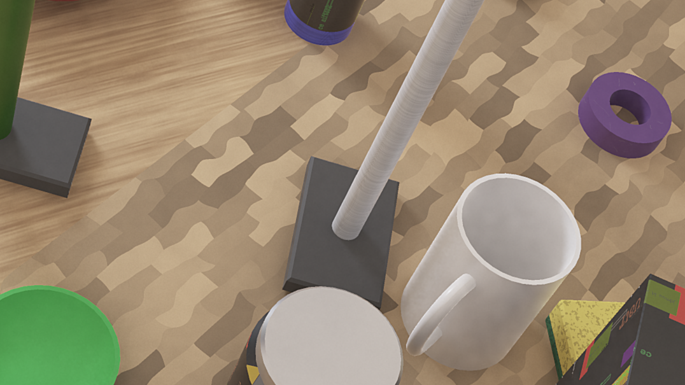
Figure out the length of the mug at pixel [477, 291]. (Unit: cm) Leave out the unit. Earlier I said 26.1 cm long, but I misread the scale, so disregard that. 12.9
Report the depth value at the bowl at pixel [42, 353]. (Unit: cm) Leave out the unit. 88
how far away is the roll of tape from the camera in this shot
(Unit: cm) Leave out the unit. 107.9
